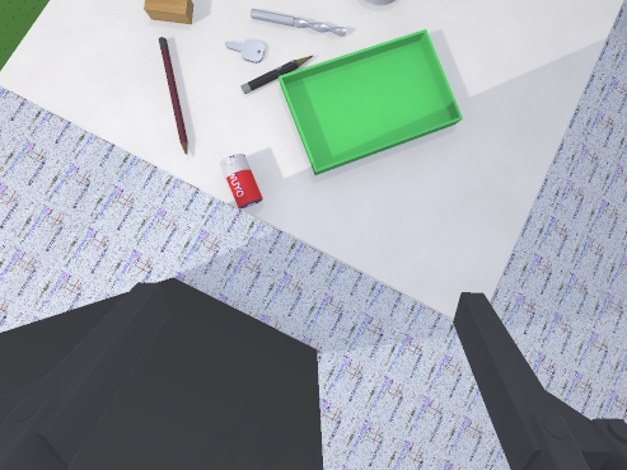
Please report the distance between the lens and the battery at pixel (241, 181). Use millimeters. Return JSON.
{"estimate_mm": 308}
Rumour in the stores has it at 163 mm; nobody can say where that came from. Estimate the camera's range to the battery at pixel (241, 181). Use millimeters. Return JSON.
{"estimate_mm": 308}
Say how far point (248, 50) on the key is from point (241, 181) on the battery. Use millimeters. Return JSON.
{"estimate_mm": 150}
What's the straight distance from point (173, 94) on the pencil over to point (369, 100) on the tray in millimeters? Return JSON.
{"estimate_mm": 208}
